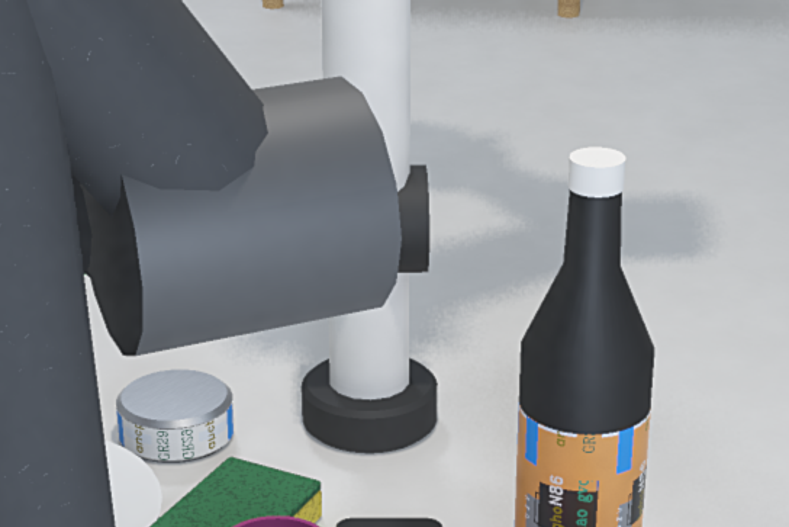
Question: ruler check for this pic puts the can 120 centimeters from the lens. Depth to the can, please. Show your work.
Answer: Distance = 120.0 cm, as given
So the depth is 120.0 cm.
